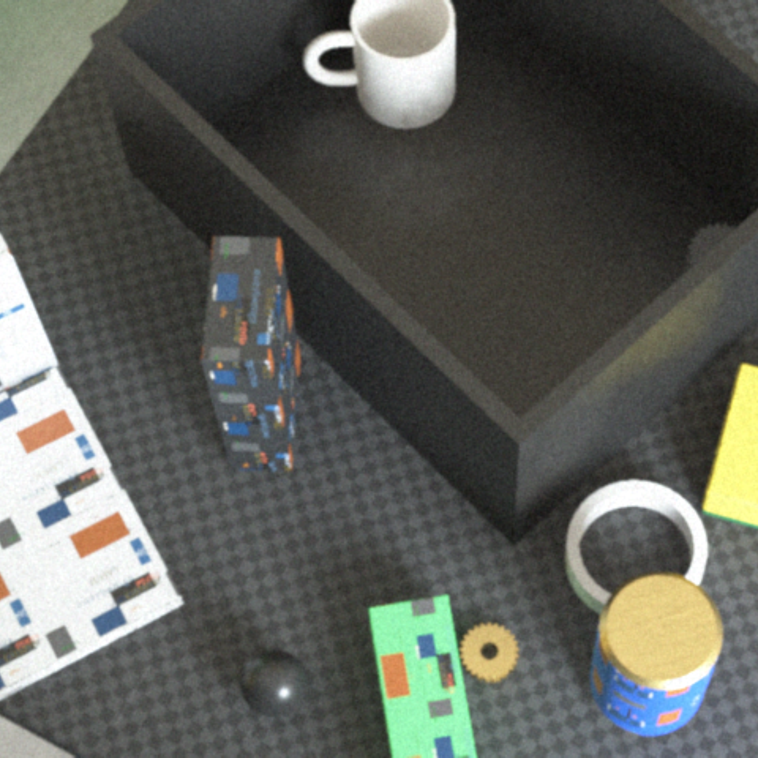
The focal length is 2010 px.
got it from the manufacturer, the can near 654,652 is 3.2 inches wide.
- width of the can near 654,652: 3.2 inches
